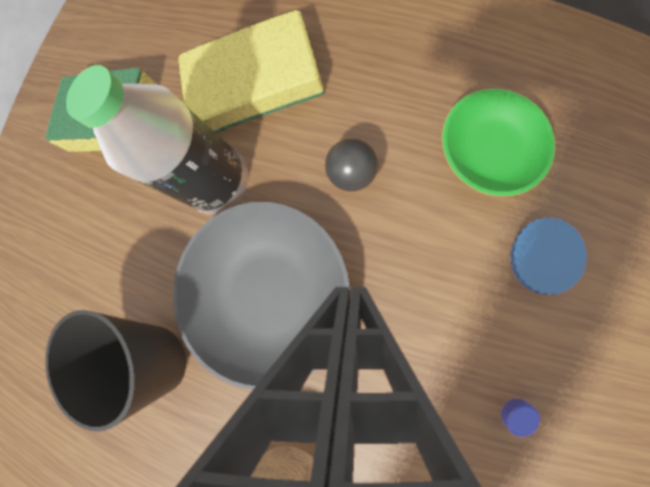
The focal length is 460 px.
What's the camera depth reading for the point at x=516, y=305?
32.1 centimetres.

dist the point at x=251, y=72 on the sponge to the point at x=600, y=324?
33.9 centimetres.

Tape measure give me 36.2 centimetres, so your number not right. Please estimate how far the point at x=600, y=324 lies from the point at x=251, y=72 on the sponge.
36.2 centimetres.

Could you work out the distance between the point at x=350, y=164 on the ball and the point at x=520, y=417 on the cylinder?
22.8 centimetres.

